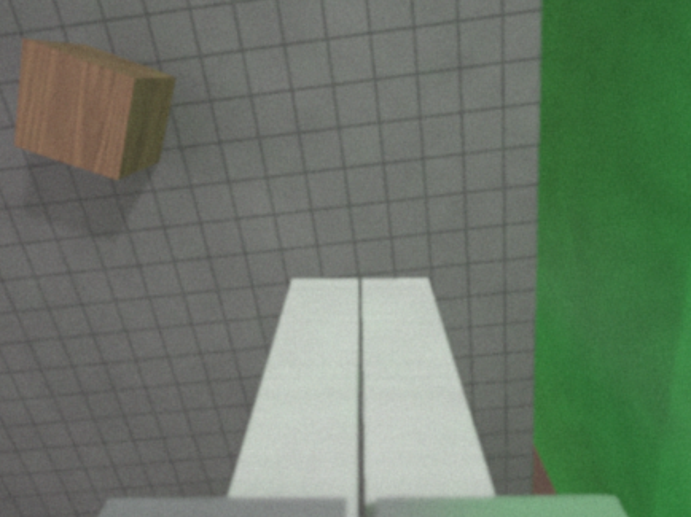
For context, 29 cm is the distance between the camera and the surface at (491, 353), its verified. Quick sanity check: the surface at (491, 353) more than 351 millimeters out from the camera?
No.

